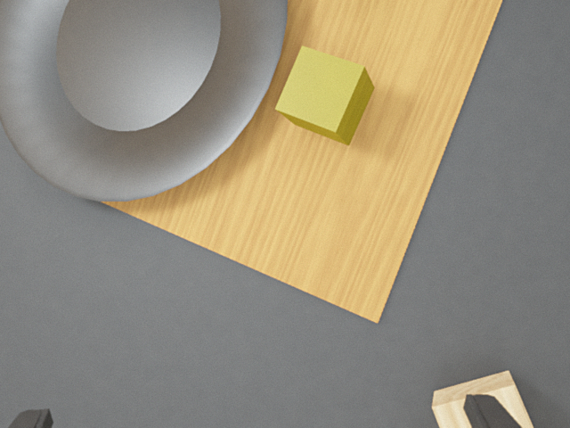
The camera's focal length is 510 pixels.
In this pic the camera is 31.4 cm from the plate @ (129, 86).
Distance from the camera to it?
31.4 cm
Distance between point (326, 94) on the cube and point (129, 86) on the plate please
around 13.6 cm
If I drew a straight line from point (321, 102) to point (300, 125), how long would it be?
around 3 cm
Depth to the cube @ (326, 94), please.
around 24.4 cm
